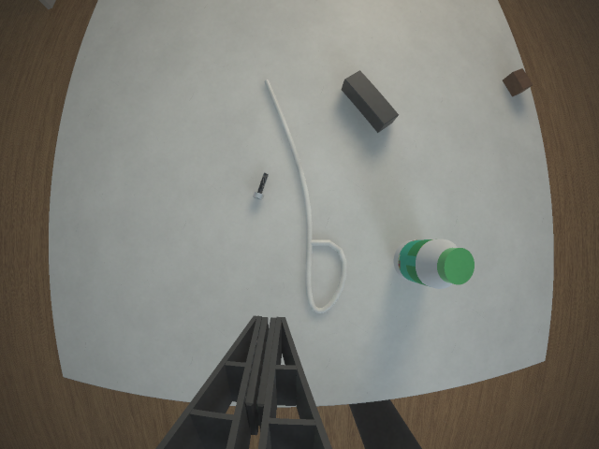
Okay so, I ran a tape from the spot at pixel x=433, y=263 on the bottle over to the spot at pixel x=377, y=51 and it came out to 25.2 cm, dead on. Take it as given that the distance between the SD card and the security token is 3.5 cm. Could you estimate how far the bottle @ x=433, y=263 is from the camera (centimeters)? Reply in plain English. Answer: The bottle @ x=433, y=263 is at a depth of 21.5 cm.
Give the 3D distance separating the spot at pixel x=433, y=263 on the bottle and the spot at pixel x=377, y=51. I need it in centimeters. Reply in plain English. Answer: In the real scene, the spot at pixel x=433, y=263 on the bottle and the spot at pixel x=377, y=51 are separated by 25.2 cm, point to point.
